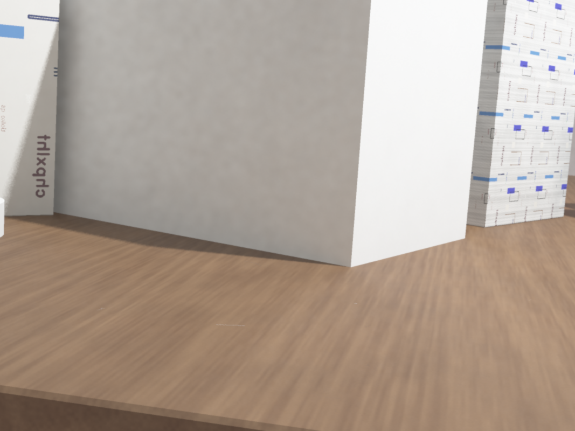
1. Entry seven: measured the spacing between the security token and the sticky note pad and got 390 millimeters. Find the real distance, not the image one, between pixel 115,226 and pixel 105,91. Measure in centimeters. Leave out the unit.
10.9
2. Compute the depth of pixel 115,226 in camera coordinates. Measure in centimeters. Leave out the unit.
68.7
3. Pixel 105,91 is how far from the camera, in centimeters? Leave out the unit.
69.5
